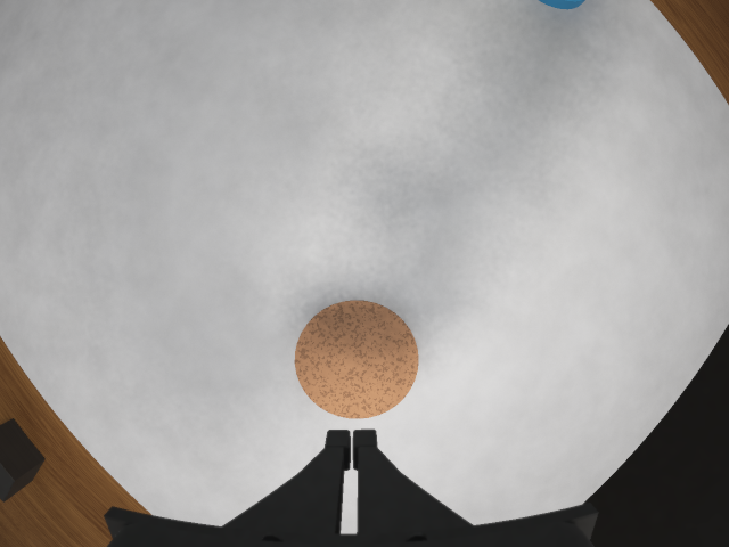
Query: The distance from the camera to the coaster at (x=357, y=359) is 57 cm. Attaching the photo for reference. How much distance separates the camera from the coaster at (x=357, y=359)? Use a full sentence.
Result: The coaster at (x=357, y=359) sits 57 cm from the camera.
